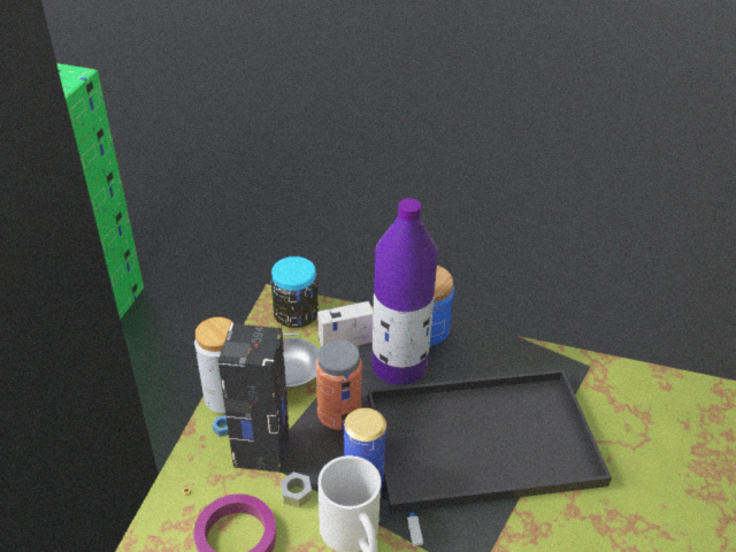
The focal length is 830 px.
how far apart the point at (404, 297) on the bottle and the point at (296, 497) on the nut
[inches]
12.1
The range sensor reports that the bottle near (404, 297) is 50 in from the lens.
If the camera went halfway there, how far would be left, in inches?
25
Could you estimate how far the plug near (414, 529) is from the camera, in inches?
46.7
